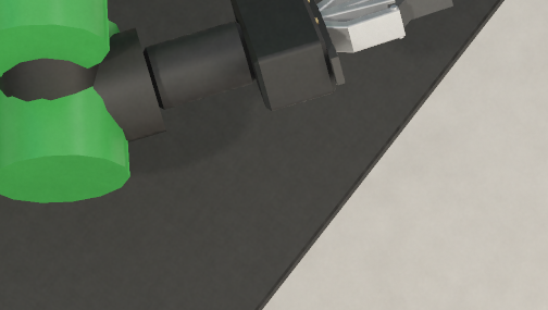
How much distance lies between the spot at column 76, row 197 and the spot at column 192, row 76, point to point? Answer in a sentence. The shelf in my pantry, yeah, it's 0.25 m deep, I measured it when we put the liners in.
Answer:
Between the spot at column 76, row 197 and the spot at column 192, row 76, the distance is 0.13 m.
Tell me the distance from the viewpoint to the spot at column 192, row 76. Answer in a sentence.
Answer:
The camera is separated from the spot at column 192, row 76 by 2.14 m.
